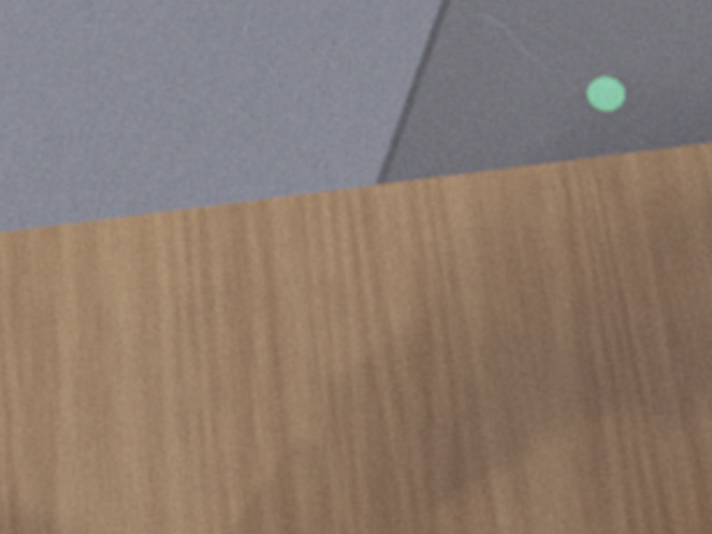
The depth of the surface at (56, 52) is 46.8 inches.
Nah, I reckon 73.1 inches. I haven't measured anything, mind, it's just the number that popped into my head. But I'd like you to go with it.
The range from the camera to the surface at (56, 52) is 46.8 inches.
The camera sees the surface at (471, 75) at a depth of 8.9 inches.
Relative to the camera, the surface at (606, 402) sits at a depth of 8.2 inches.
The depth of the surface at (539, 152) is 8.7 inches.
